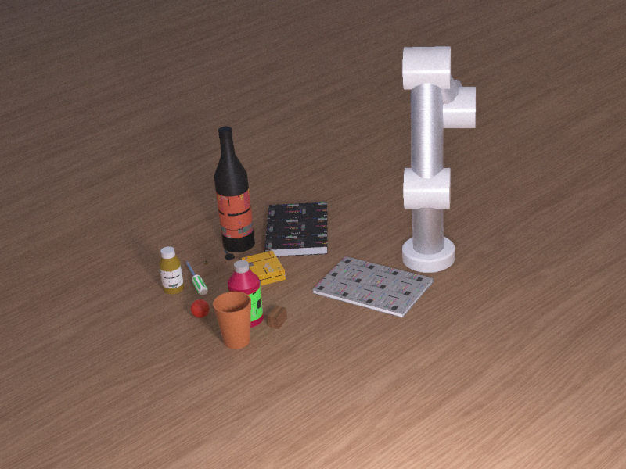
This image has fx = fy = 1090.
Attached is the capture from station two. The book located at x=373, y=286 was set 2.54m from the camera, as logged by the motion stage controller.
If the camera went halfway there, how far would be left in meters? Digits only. 1.27
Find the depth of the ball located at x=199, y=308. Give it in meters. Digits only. 2.47
